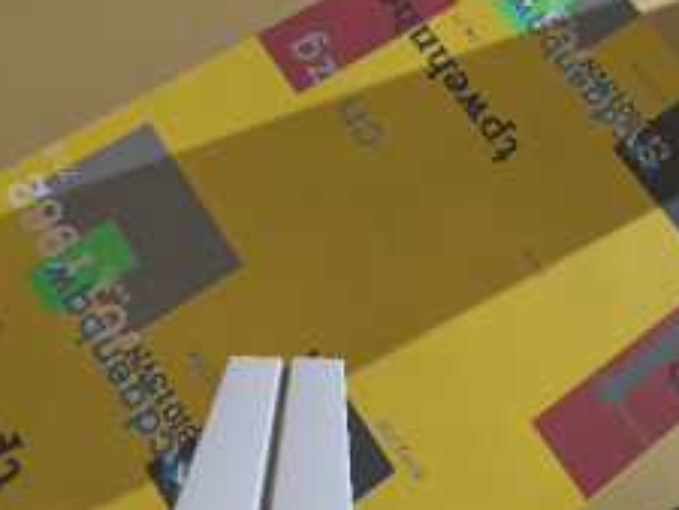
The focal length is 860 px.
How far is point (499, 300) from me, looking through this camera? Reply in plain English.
Its depth is about 9 inches.
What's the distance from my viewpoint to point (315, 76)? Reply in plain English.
Looks like 9 inches.
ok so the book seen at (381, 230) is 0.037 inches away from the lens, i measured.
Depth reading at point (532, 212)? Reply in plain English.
The camera is 9 inches from point (532, 212).
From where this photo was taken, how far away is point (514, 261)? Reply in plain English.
Its depth is about 9 inches.
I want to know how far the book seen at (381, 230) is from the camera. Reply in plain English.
That 0.037 inches doesn't fit this picture. I'd estimate 9 inches.
